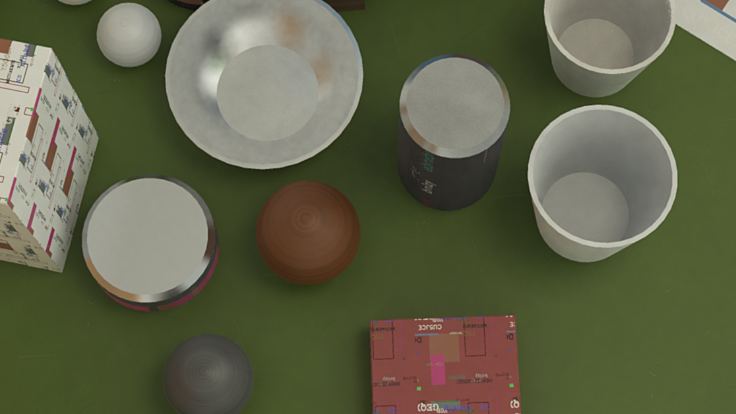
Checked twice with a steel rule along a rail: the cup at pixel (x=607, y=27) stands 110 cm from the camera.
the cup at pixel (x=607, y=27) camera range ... 110 cm
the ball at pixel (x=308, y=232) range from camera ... 99.5 cm
